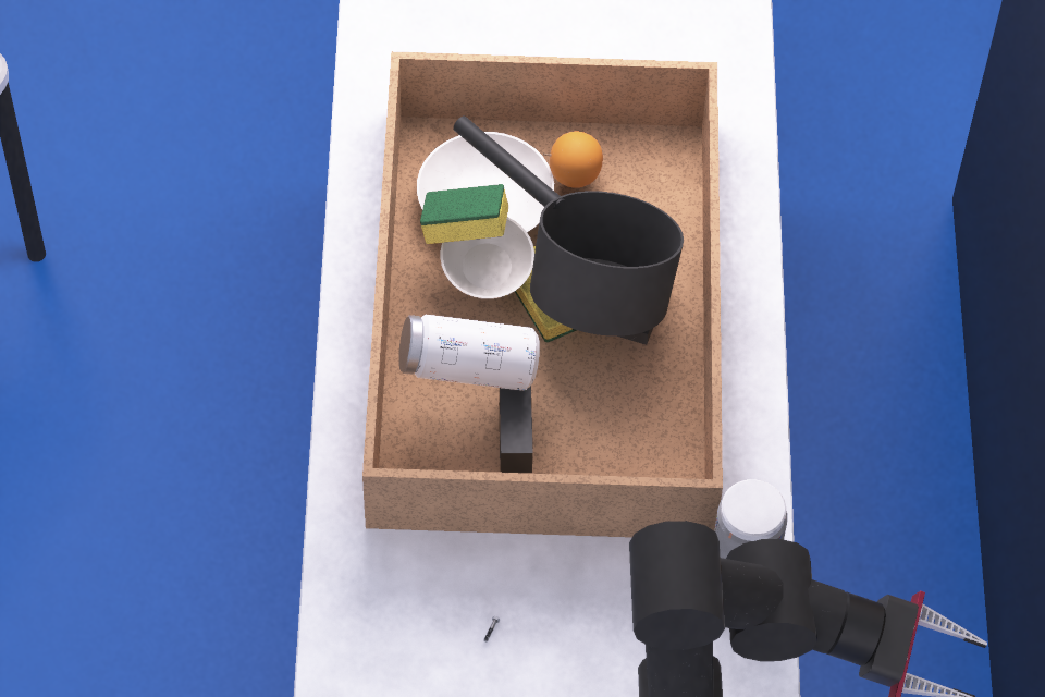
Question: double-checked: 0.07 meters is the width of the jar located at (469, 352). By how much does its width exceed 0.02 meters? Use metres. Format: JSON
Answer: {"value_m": 0.05}

